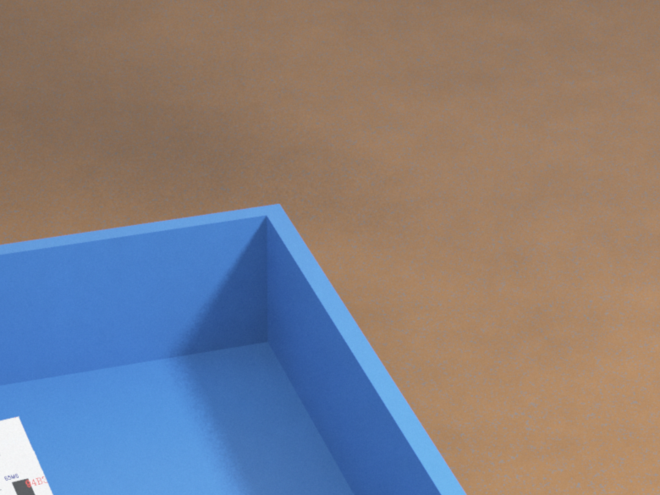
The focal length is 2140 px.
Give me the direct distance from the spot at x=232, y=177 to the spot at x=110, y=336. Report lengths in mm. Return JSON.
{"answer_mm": 215}
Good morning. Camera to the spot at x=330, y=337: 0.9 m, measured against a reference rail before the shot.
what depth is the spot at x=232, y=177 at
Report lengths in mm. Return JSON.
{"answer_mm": 1158}
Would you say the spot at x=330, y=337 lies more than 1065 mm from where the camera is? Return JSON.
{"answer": false}
